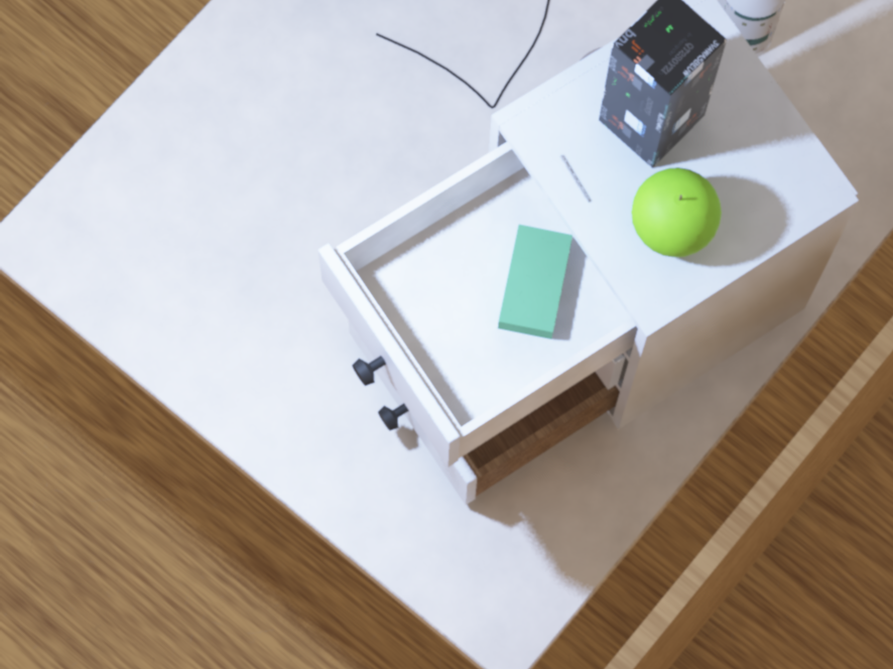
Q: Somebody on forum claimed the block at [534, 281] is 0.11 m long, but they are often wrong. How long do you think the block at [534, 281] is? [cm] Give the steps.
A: Depth ≈ 258.8 cm
Edges: (524, 334), (545, 230)
Apparent span = √((545 − 524)² + (334 − 230)²) = 106 px
Focal length ≈ 2690 px
Real span = depth × apparent span ÷ focal length = 258.8 × 106 ÷ 2690 = 10.2 cm
